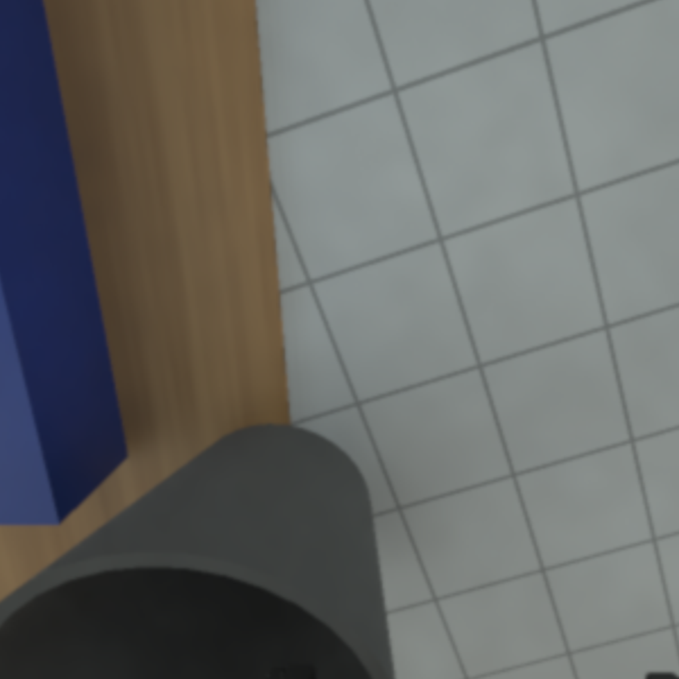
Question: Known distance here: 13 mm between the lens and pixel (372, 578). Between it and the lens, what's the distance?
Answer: About 13.4cm, going by the photo. Is 13 mm a typo?

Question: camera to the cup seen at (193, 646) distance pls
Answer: 17.4cm.

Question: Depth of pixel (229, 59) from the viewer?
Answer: 16.3cm.

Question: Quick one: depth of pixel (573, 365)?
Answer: 17.3cm.

